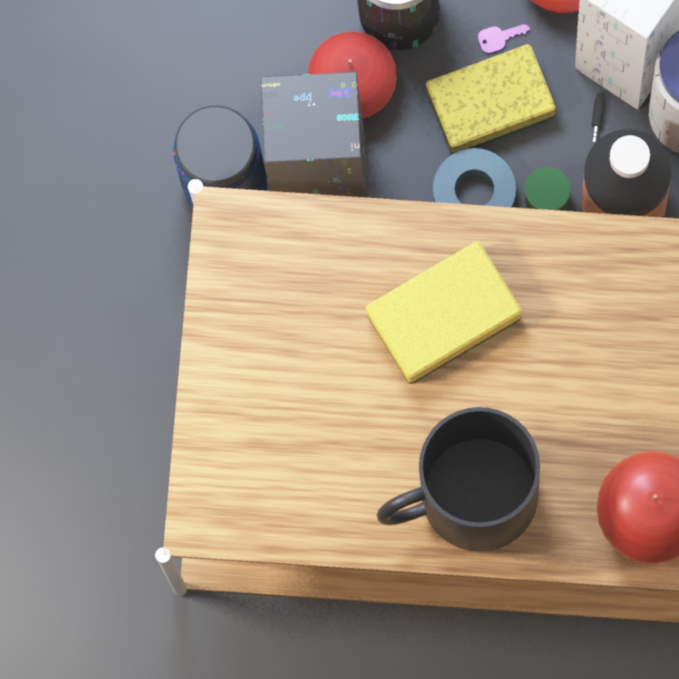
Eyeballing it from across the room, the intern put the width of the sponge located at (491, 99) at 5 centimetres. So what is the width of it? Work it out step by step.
Depth ≈ 322.5 cm
Opposite edges: (477, 62), (504, 135)
Size in the image = sqrt((504 - 477)^2 + (135 - 62)^2) = 78 px
Focal length ≈ 4010 px
True size = depth * size in the image / focal length = 322.5 * 78 / 4010 = 6.3 cm
